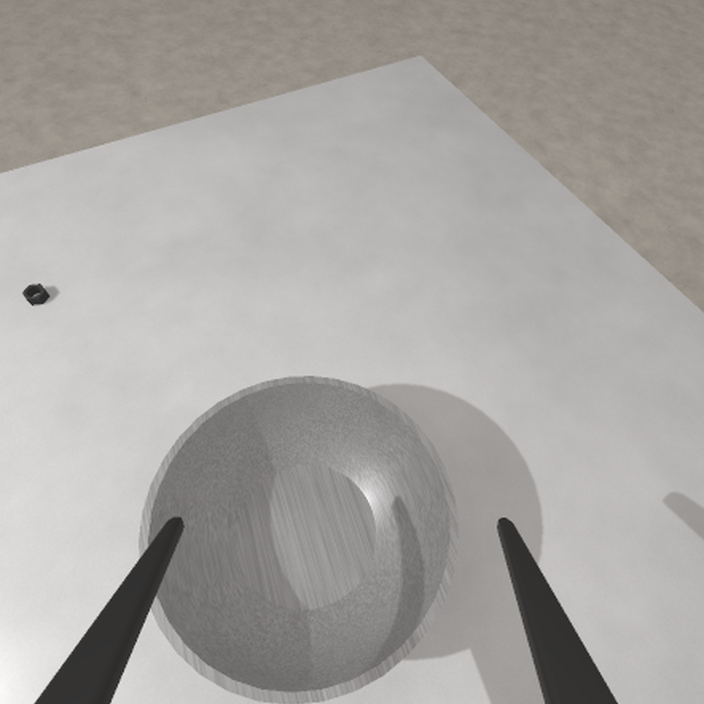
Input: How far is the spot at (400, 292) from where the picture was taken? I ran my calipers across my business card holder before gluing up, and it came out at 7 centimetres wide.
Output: ~26 centimetres
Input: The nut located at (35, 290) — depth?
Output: ~24 centimetres
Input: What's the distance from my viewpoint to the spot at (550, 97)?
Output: ~176 centimetres
